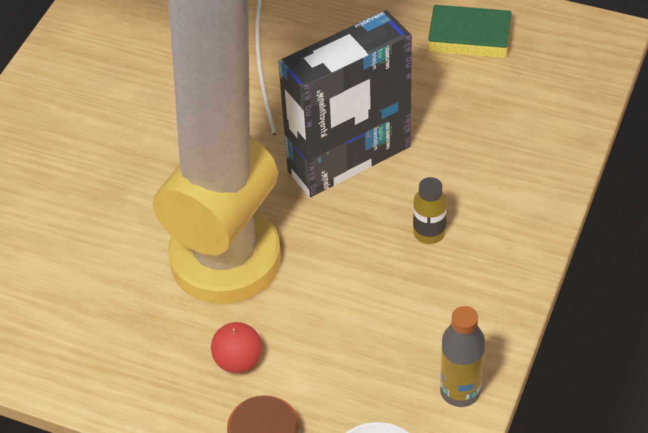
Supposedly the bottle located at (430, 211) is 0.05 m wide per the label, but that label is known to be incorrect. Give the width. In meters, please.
0.04
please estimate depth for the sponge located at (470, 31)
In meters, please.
2.18
